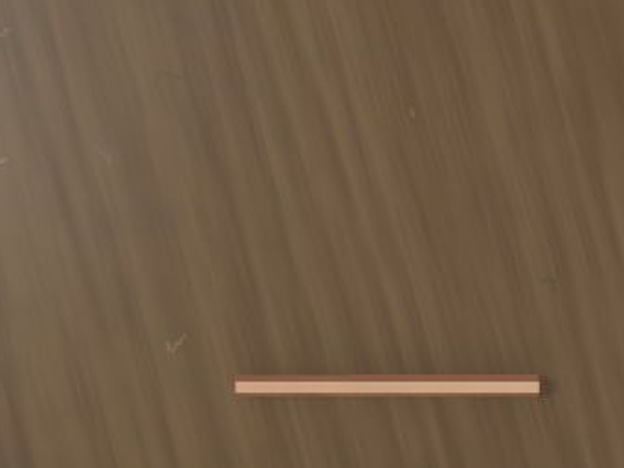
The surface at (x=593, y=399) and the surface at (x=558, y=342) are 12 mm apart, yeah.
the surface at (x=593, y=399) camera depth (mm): 174
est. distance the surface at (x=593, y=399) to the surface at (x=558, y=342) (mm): 12
